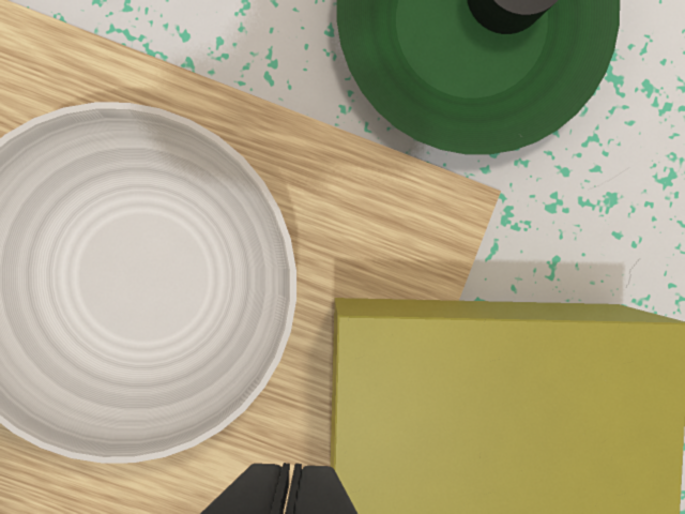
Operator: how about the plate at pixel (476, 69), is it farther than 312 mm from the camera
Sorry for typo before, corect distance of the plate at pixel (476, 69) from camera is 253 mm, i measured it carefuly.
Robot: no
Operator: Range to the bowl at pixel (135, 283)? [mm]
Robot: 251
